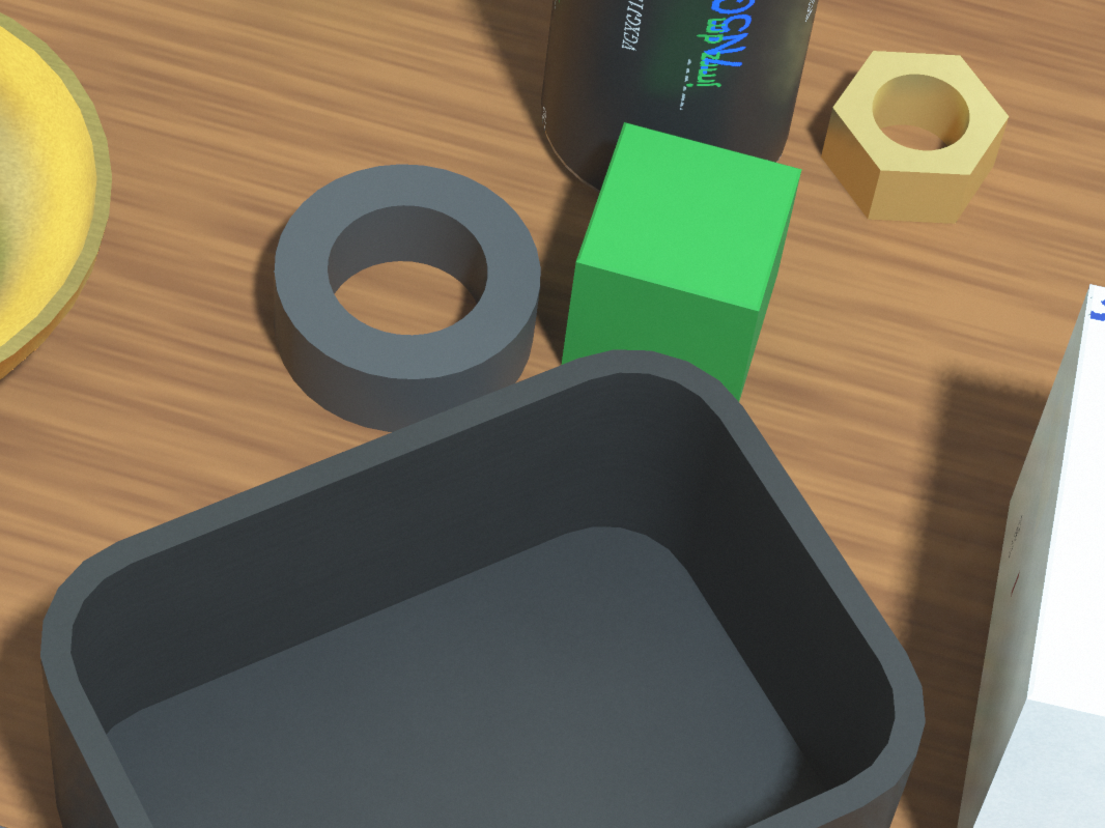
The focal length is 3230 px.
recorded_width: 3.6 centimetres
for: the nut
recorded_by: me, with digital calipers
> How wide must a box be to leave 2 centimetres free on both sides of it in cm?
7.6 centimetres.
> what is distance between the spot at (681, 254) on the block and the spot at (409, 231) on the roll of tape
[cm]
~6.5 centimetres.
